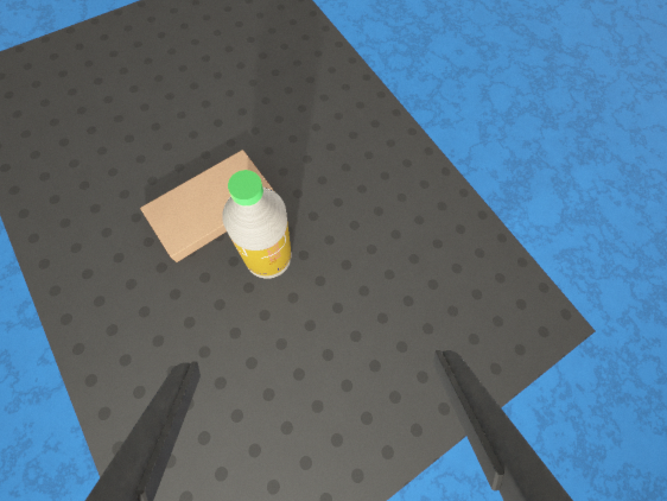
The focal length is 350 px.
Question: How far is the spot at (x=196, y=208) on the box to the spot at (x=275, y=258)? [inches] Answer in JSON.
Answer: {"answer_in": 6.4}

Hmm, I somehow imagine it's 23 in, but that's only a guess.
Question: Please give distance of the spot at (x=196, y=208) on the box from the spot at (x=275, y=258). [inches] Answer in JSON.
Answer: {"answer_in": 6.4}

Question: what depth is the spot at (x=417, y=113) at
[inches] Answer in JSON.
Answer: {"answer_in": 67.1}

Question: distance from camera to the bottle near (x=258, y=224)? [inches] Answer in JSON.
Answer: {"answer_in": 13.6}

